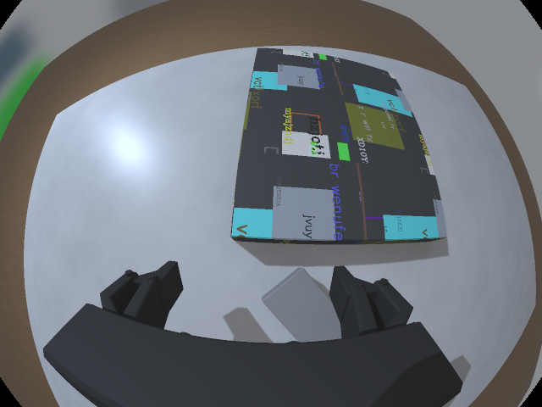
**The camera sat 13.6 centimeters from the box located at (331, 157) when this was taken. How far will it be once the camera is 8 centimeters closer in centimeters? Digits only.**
5.6

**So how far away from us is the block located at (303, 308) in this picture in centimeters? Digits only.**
10.7

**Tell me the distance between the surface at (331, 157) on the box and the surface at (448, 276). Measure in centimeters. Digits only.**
16.6

